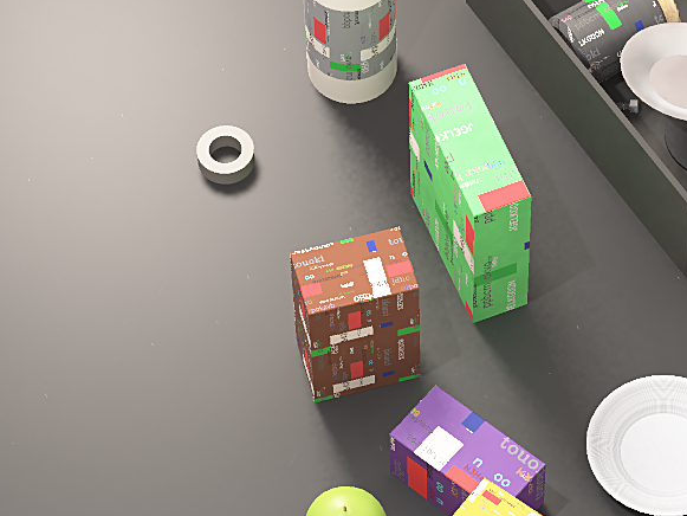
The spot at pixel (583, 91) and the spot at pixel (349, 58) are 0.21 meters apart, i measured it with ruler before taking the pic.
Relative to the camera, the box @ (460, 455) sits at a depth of 2.76 meters.
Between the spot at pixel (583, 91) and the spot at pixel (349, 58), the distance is 0.21 meters.
